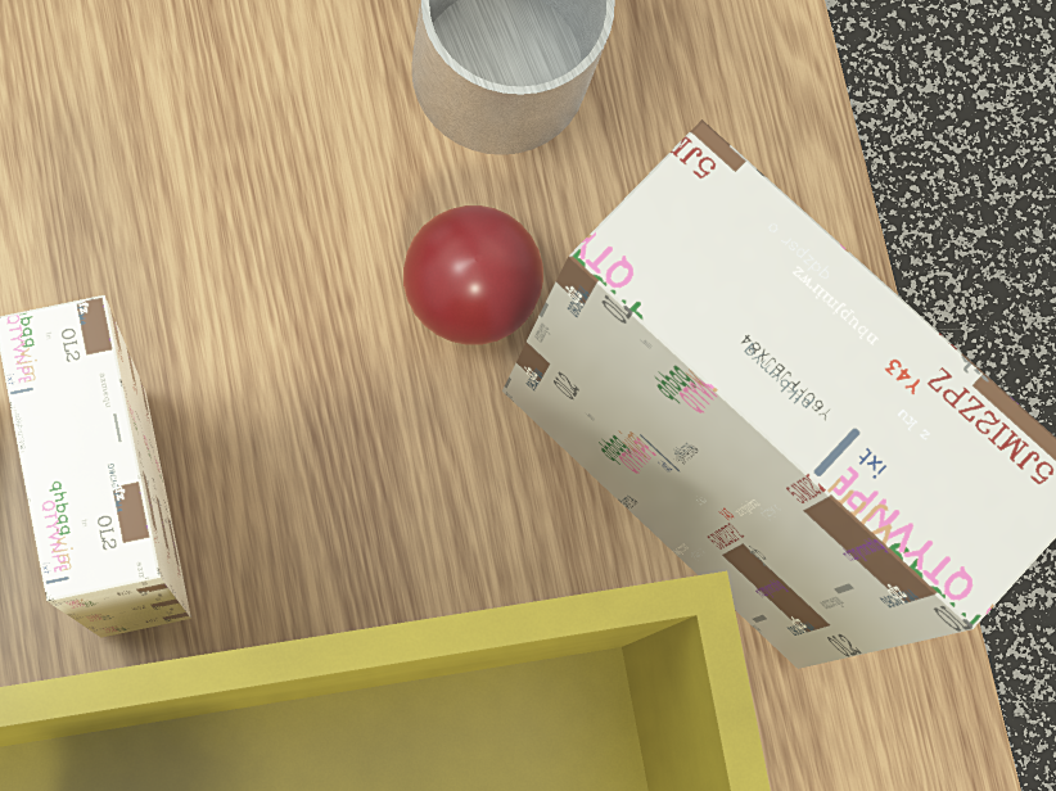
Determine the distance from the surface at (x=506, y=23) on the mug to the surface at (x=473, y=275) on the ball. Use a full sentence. From the surface at (x=506, y=23) on the mug to the surface at (x=473, y=275) on the ball it is 0.131m.
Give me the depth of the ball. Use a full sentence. The depth of the ball is 0.816m.
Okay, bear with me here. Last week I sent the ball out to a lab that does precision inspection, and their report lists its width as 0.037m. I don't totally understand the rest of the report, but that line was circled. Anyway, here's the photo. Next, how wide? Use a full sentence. The ball measures 0.037m across.
